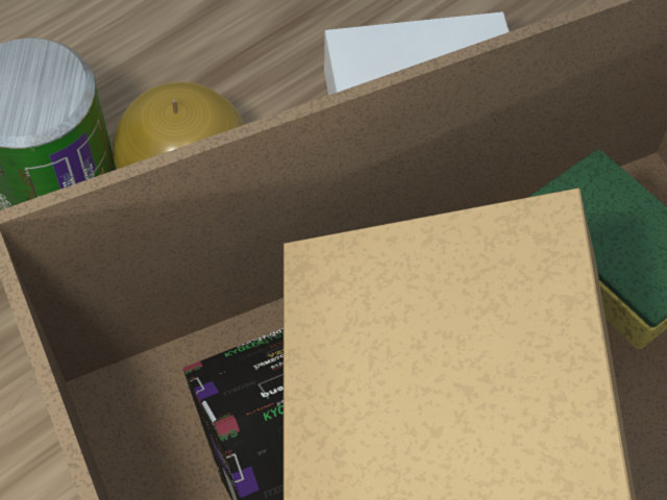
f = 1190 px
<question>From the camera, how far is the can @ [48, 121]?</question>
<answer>24.4 inches</answer>
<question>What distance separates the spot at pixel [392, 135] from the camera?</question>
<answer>23.5 inches</answer>
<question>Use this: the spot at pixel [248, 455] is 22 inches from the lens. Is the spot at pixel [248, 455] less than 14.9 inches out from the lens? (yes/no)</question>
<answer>no</answer>
